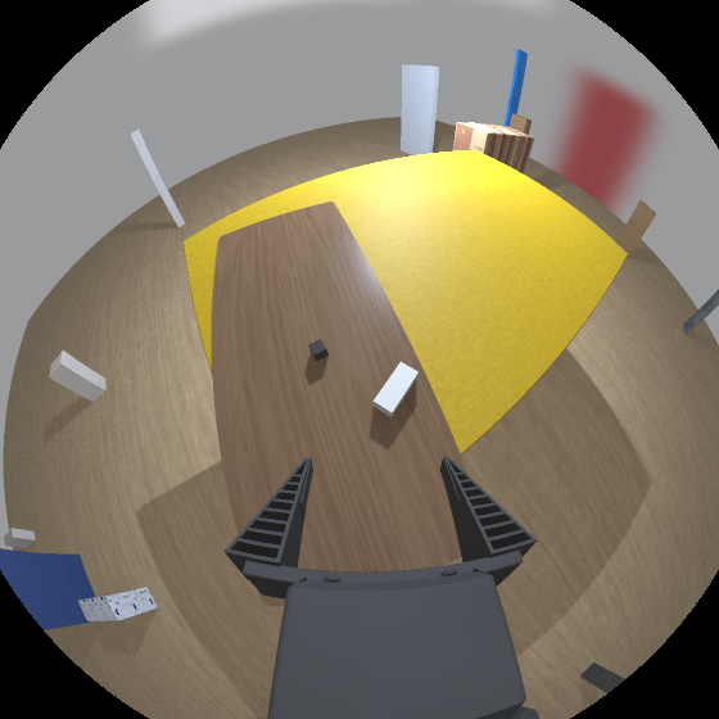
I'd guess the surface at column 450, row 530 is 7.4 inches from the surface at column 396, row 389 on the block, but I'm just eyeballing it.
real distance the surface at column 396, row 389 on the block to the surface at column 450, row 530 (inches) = 6.9
